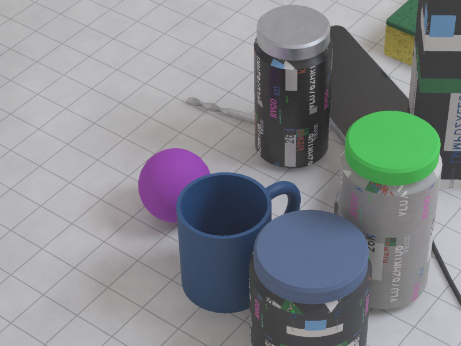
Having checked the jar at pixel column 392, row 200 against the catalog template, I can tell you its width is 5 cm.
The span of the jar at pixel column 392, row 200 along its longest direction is 11 cm.
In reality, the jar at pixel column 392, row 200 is 5 cm wide.
